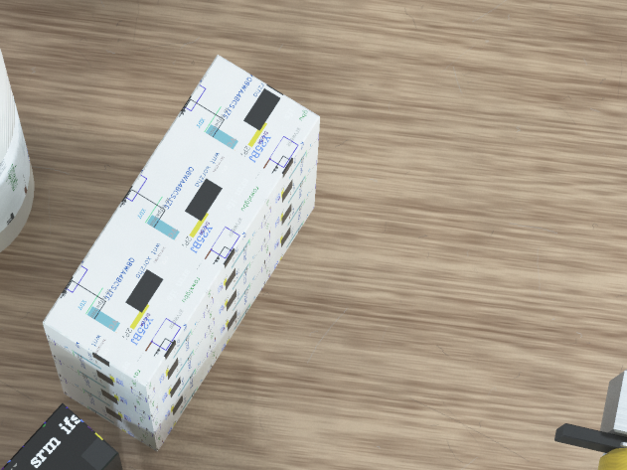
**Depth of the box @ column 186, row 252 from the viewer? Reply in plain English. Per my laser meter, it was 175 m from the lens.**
It looks closer to 175 centimetres, so I'd double-check that 175 m.

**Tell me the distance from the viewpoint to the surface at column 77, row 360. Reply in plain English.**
About 179 centimetres.

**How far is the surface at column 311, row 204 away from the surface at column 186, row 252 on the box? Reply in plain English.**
They're about 20 centimetres apart.

